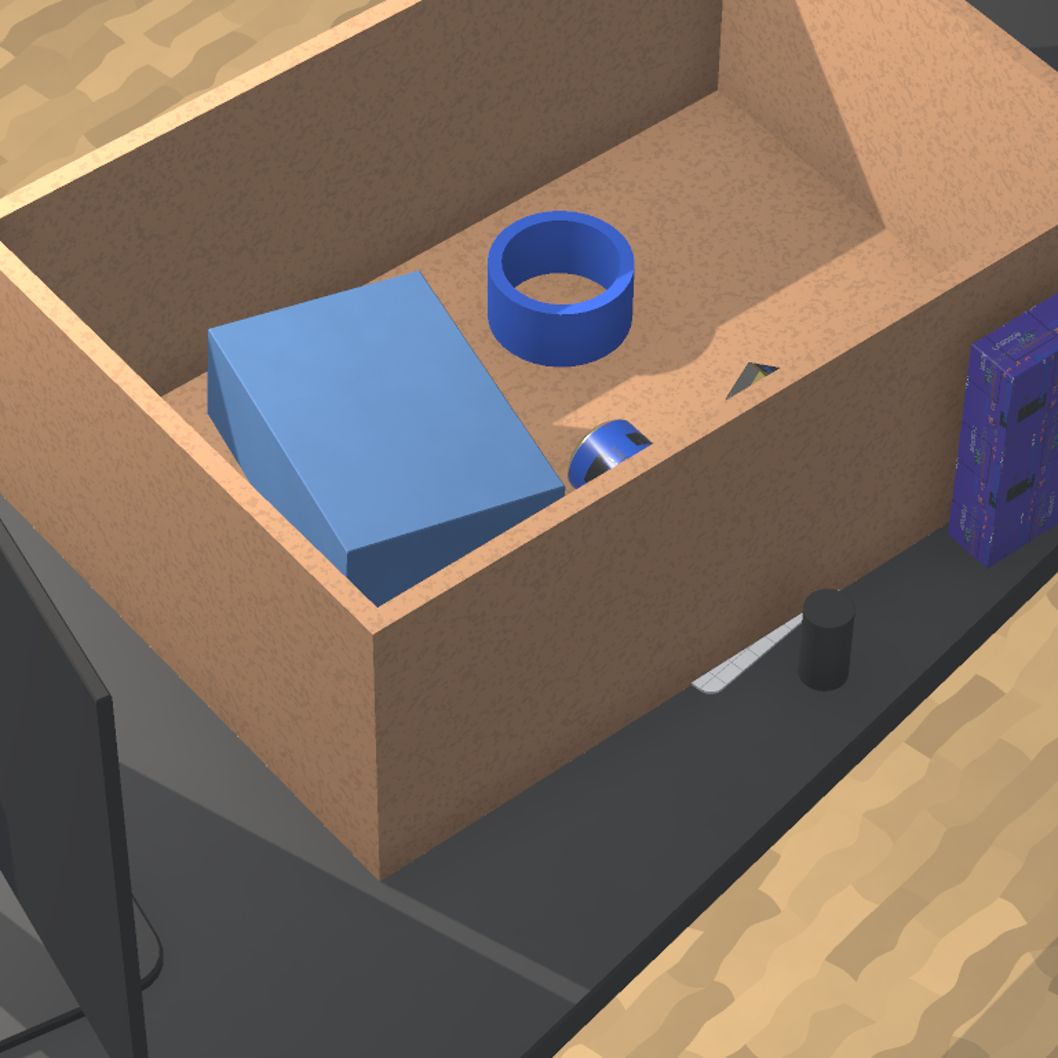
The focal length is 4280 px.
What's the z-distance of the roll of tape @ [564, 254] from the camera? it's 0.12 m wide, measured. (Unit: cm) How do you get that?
Actual size = 12.0 cm (from the question)
Endpoints: (488, 289), (633, 289)
Size in pixels = 633 − 488 = 145 px
Distance from the camera = focal length × actual size ÷ size in pixels = 4280 × 12.0 ÷ 145 = 354.2 cm
